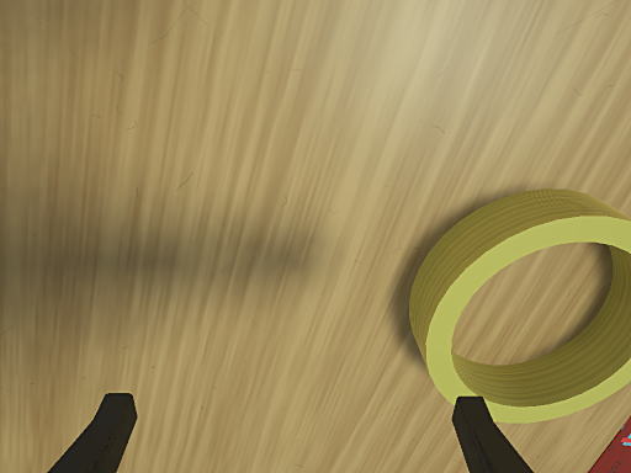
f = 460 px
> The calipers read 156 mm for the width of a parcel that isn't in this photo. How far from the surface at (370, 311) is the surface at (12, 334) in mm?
141 mm
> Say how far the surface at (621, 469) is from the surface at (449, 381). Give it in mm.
153 mm
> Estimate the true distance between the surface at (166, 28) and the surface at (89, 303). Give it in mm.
105 mm
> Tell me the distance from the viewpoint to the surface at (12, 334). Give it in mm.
180 mm
